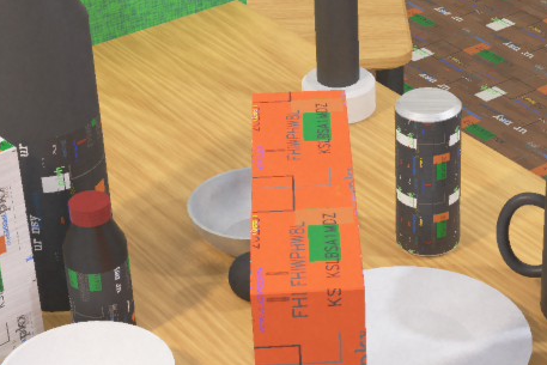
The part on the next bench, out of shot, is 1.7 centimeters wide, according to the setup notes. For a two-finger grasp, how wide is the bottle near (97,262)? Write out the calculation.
Distance from the camera ≈ 115.1 cm
Edges: (65, 263), (127, 256)
Size in pixels = √((127 − 65)² + (263 − 256)²) = 62 px
Focal length ≈ 1560 px
Physical size = distance from the camera × size in pixels / focal length = 115.1 × 62 / 1560 = 4.6 cm
